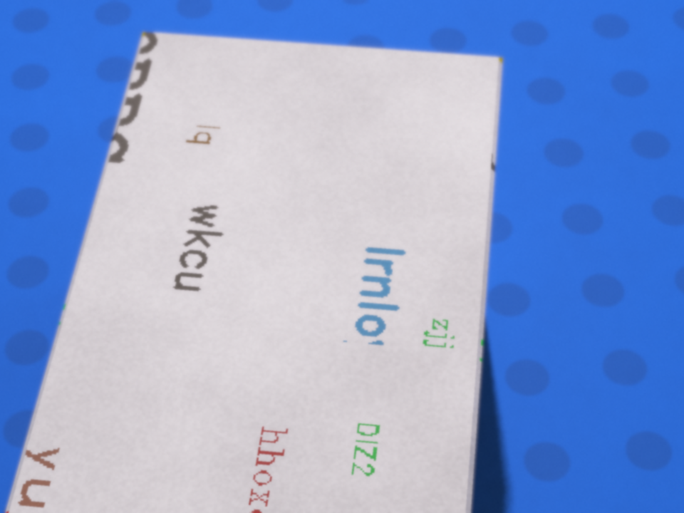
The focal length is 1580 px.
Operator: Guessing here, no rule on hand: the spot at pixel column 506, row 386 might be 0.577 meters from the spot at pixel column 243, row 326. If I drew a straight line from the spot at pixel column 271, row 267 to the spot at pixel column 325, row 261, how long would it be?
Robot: ~0.009 meters
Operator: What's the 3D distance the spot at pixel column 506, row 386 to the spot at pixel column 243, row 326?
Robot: I get 0.094 meters.
